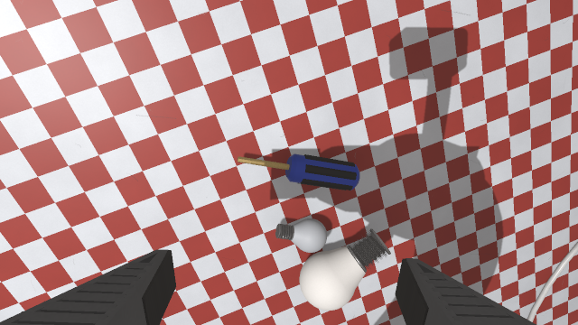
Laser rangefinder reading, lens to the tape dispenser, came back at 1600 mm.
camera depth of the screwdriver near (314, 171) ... 238 mm.
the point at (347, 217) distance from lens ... 283 mm.
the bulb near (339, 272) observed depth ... 253 mm.
